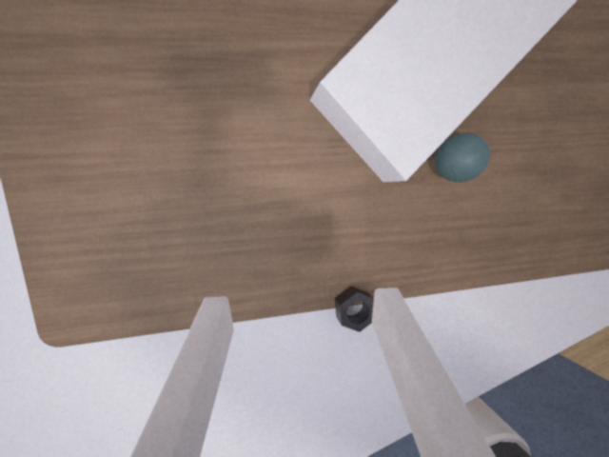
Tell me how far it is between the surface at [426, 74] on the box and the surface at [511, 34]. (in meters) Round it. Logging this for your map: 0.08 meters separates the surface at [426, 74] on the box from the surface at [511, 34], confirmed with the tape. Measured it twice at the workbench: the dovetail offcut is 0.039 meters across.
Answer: That's given as 0.08 meters.
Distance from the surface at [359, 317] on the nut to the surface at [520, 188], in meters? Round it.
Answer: Straight line: 0.22 meters.
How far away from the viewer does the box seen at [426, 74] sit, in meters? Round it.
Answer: The camera is 0.21 meters from the box seen at [426, 74].
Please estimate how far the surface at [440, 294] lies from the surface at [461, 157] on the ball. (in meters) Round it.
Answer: It comes to 0.15 meters.
